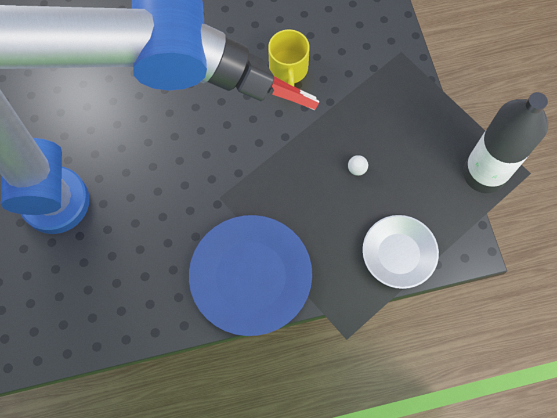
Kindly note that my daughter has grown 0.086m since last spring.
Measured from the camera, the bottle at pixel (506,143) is 1.172m away.
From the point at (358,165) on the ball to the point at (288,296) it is 0.292m.
